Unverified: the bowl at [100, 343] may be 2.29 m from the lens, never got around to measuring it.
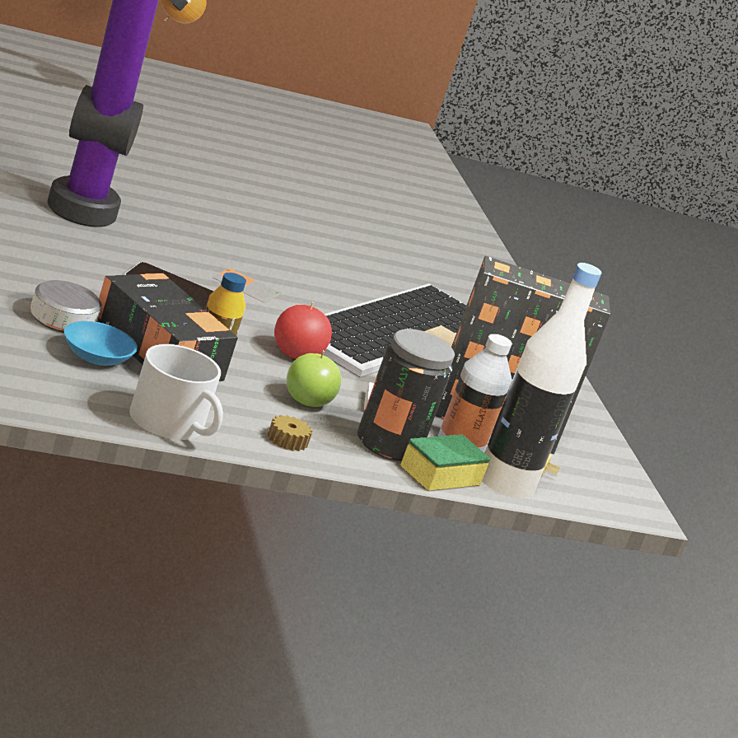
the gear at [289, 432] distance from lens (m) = 2.39
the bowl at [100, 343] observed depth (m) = 2.48
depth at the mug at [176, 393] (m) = 2.3
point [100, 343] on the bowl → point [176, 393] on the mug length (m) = 0.22
